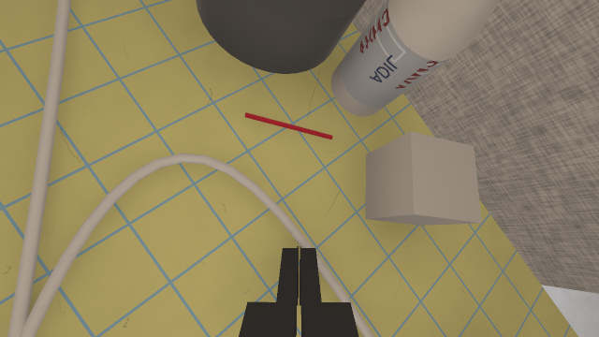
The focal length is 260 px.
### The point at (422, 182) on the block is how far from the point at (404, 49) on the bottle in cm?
6.7 centimeters

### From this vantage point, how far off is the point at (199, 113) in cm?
15.4 centimeters

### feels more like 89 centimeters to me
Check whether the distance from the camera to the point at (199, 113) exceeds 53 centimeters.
nope

